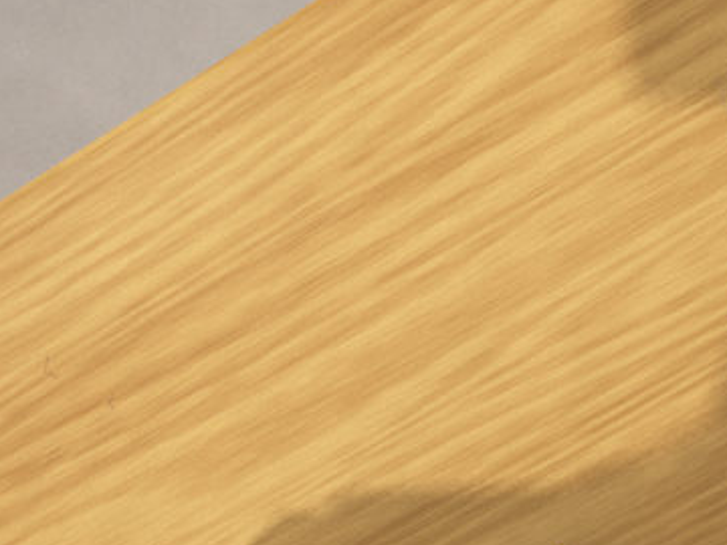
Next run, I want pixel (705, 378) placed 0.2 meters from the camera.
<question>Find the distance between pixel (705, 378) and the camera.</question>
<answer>It's roughly 0.165 meters from the lens.</answer>
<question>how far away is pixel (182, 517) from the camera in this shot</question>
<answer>About 0.176 meters from the camera.</answer>
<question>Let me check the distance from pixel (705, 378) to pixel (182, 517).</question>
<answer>It's about 0.109 meters.</answer>
